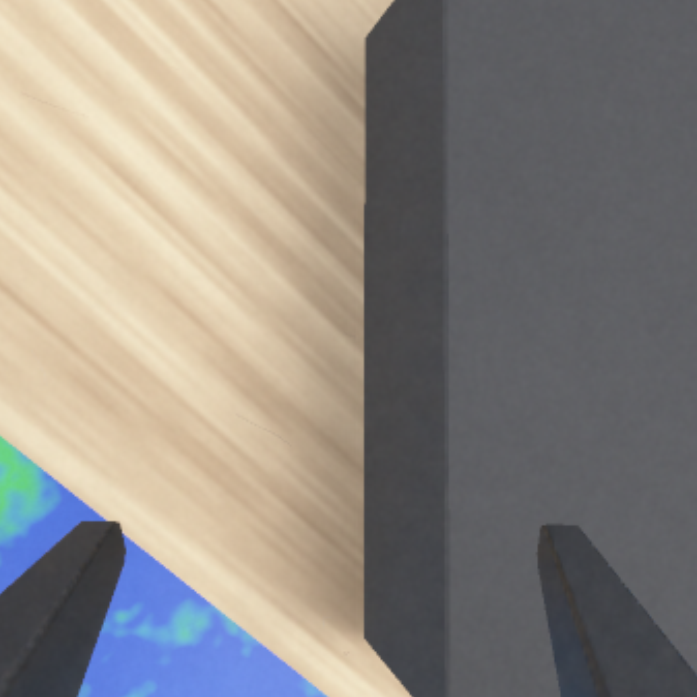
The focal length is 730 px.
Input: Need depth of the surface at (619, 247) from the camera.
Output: 178 mm.
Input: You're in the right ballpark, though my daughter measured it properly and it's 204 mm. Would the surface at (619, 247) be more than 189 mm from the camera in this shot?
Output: Yes.
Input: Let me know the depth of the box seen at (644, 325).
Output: 206 mm.
